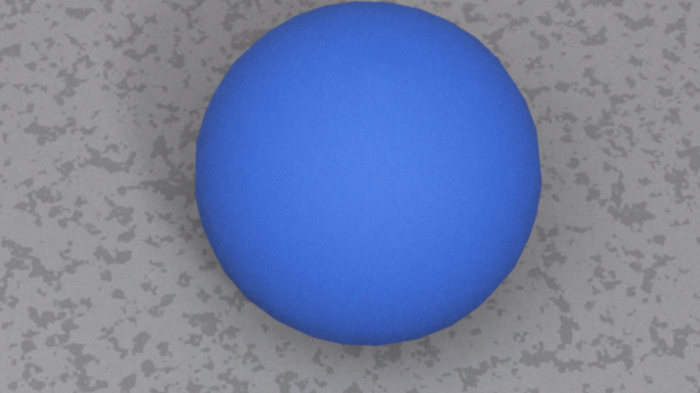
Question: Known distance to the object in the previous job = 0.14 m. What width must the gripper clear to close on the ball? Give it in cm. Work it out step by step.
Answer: Depth: about 28.0 cm
Endpoints: (195, 173), (540, 173)
Size in pixels = 540 - 195 = 345 px
Focal length: about 1760 px
Real size = depth * size in pixels / focal length = 28.0 * 345 / 1760 = 5.5 cm
